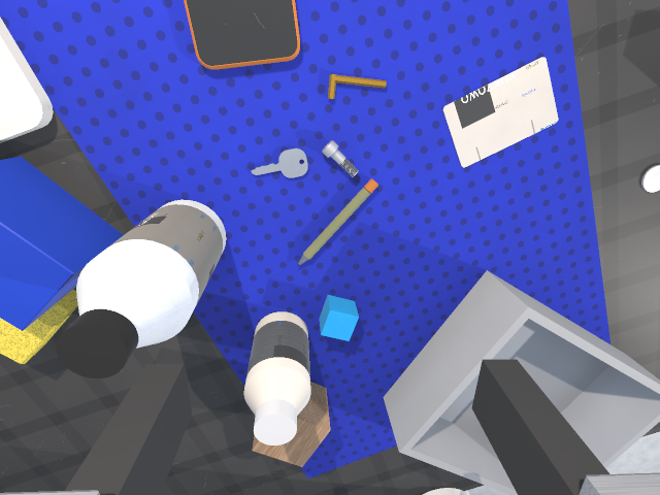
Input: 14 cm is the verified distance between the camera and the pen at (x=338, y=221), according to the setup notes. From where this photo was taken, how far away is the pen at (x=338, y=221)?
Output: The depth is 14 cm.
